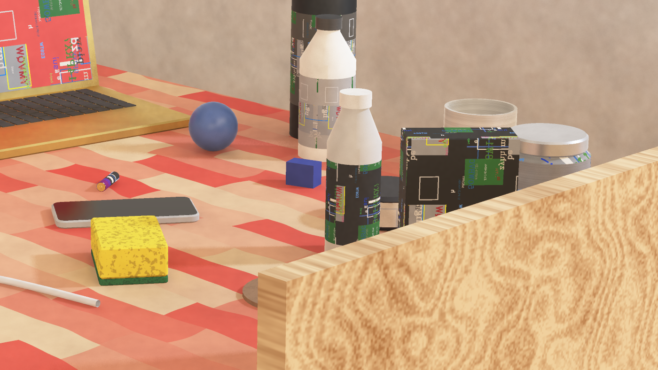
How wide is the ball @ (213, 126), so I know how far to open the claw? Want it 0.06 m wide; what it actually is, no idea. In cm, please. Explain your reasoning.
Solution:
Depth ~ 205.1 cm
Edges: (188, 126), (237, 126)
Apparent size = 237 - 188 = 49 px
Focal length ~ 1820 px
Real size = depth * apparent size / focal length = 205.1 * 49 / 1820 = 5.5 cm
